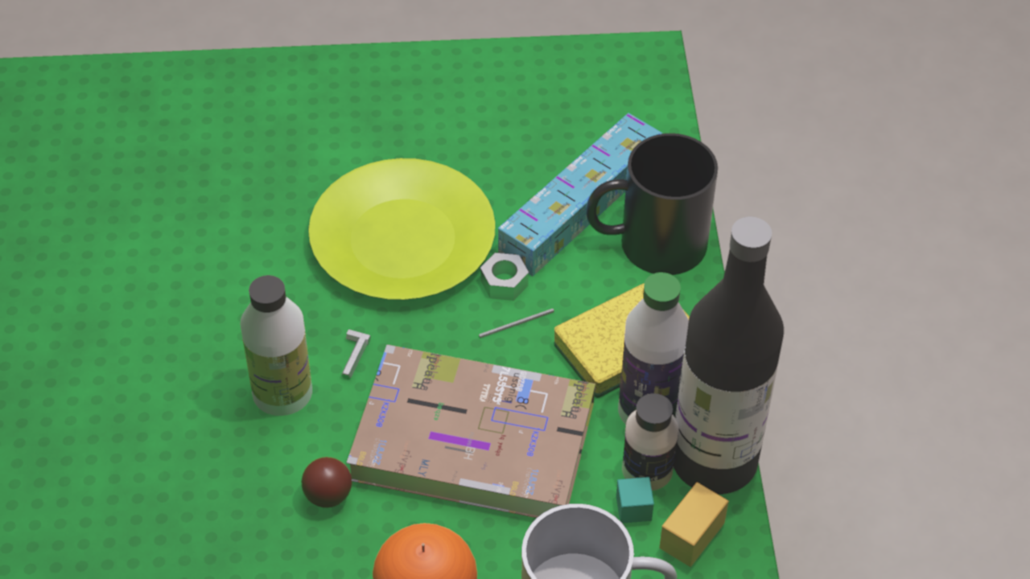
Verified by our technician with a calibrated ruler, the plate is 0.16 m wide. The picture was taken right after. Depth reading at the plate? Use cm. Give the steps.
Physical size = 16.0 cm, as given
Endpoints: (309, 228), (494, 228)
Apparent size = 494 - 309 = 185 px
Focal length ≈ 1860 px
Distance = focal length × physical size / apparent size = 1860 × 16.0 / 185 = 160.9 cm
